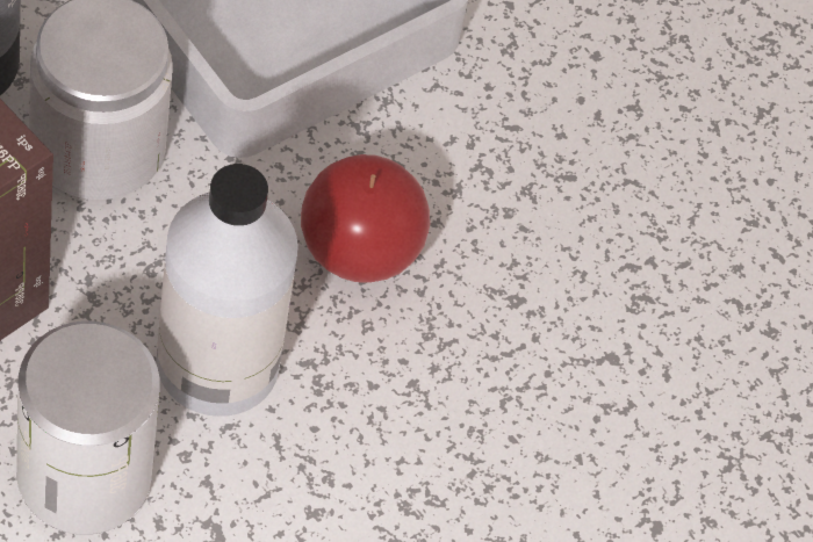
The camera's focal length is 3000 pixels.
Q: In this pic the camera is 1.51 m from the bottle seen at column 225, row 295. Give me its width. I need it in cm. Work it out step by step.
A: Distance ≈ 151.0 cm (given)
Opposite edges: (162, 283), (289, 296)
Apparent size = √((289 − 162)² + (296 − 283)²) = 128 px
True size = distance × apparent size / focal length = 151.0 × 128 / 3000 = 6.4 cm
